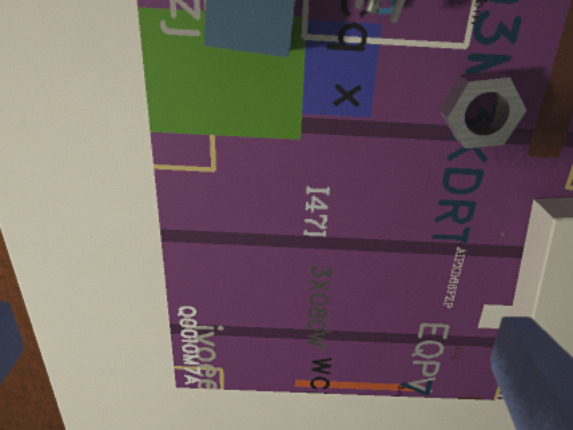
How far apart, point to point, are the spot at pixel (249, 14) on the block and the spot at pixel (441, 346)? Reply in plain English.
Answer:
The vector from the spot at pixel (249, 14) on the block to the spot at pixel (441, 346) has a length of 7in.
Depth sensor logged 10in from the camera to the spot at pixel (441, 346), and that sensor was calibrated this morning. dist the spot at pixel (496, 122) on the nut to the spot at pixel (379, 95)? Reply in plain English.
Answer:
The 3D distance between the spot at pixel (496, 122) on the nut and the spot at pixel (379, 95) comes to 2in.
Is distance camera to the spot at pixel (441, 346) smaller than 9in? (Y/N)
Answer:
N.
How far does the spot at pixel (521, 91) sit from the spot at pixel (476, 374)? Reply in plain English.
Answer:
A string stretched from the spot at pixel (476, 374) to the spot at pixel (521, 91) would measure 6in.
